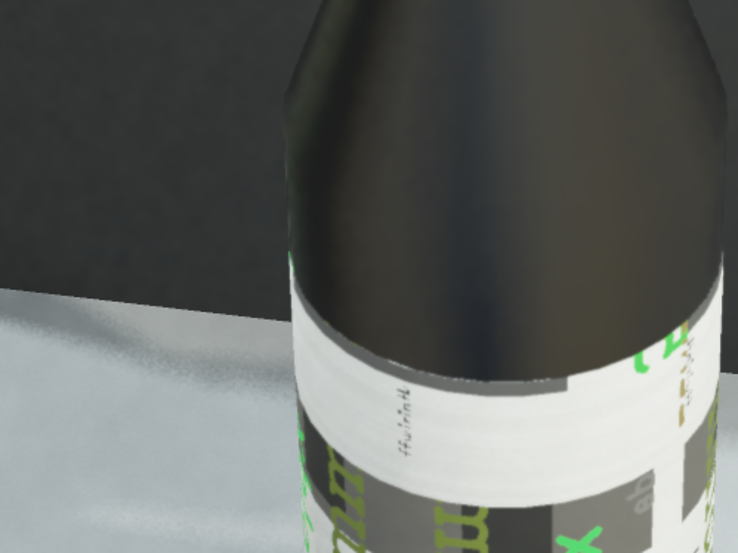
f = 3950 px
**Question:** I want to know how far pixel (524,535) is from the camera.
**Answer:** 542 mm

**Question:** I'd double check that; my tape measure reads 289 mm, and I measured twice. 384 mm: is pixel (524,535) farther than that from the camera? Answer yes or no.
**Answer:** no

